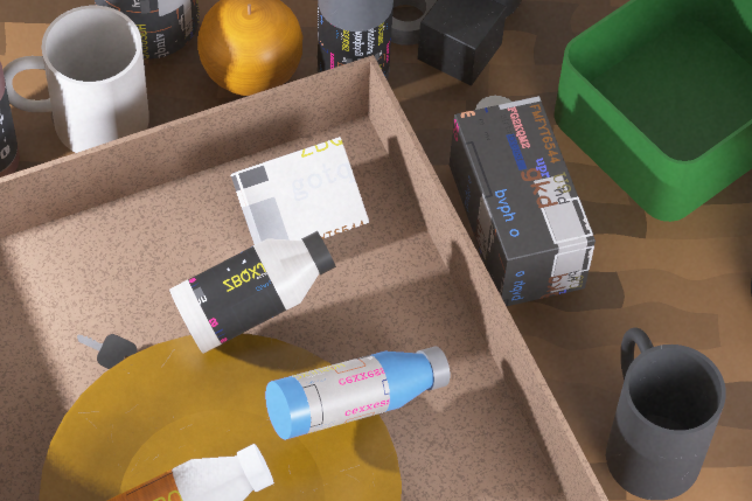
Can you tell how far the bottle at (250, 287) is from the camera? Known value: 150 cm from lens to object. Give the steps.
Depth ≈ 150.0 cm, as given
Answer: 150.0 cm
